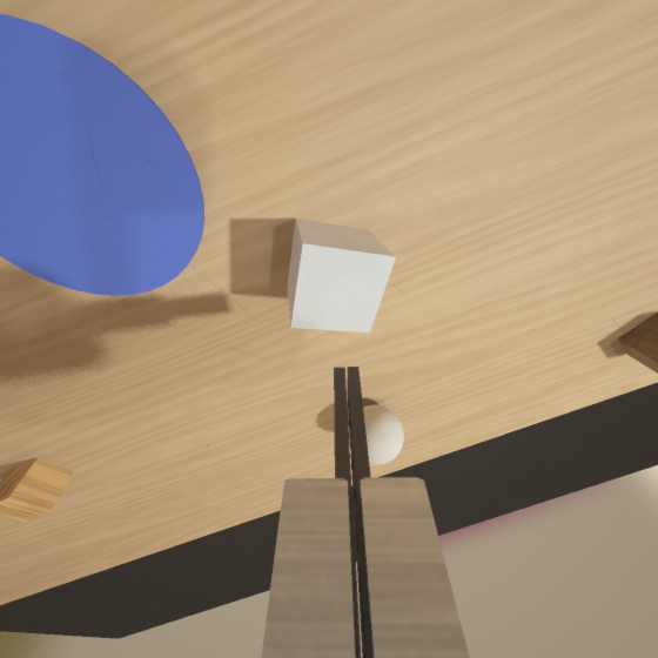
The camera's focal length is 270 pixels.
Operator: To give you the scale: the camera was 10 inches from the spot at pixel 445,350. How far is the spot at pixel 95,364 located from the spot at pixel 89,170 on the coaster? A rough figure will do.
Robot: 5 inches
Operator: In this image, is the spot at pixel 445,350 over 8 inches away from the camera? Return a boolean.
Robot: true
